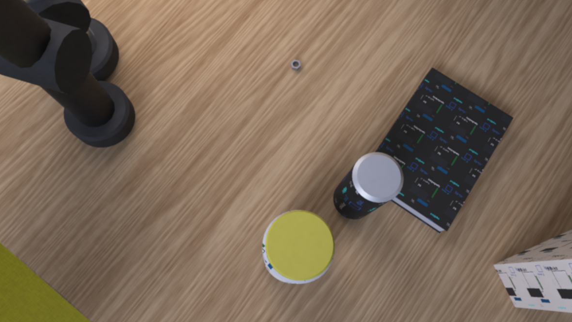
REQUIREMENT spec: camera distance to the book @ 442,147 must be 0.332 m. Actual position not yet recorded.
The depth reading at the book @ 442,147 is 0.58 m.
